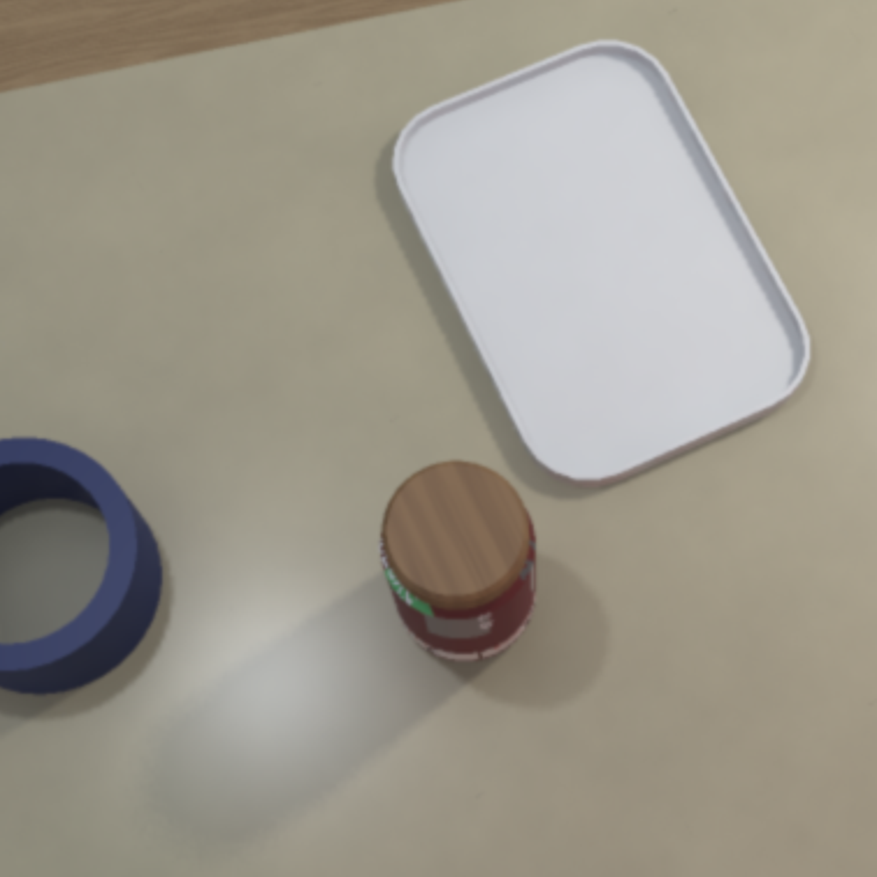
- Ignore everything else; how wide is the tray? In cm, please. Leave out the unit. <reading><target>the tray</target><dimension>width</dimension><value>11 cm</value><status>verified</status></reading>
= 11
